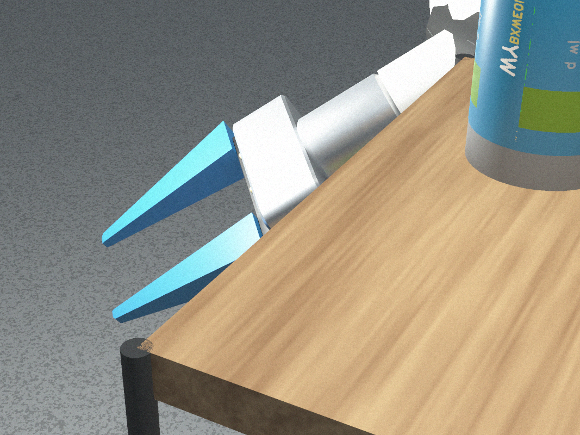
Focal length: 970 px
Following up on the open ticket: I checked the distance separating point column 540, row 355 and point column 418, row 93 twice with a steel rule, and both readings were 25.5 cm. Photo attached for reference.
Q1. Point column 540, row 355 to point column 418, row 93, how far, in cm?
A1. 25.5 cm

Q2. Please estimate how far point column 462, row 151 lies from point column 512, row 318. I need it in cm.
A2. 9.4 cm

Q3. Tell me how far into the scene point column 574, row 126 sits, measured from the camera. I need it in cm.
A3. 28.7 cm

